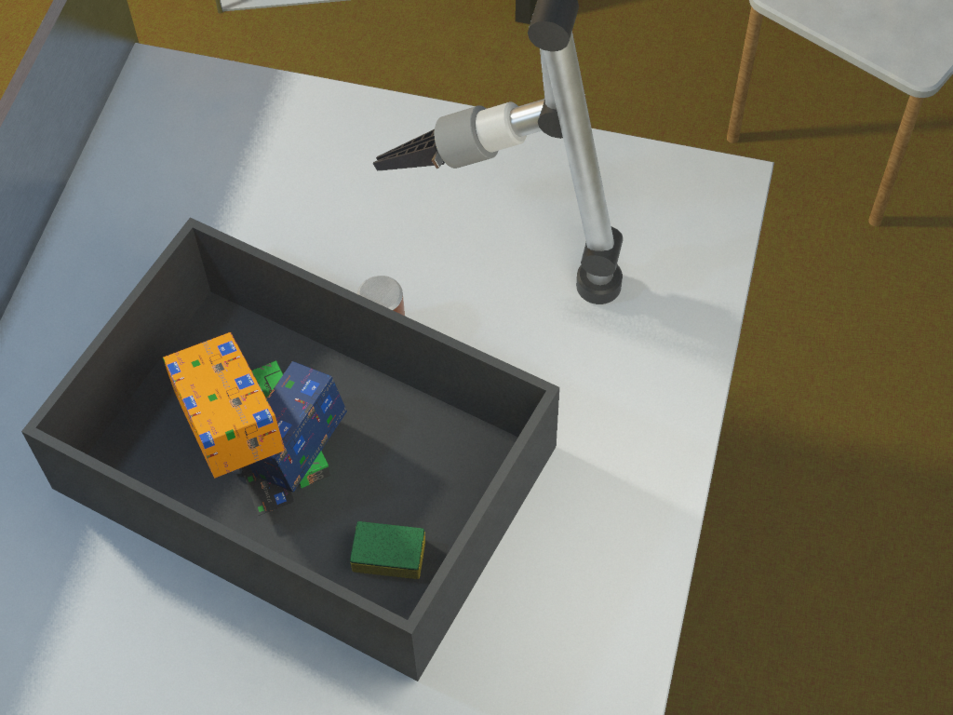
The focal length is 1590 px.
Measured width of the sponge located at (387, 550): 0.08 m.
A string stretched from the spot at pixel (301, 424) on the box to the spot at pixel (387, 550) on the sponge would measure 0.25 m.
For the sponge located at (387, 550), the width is 0.08 m.
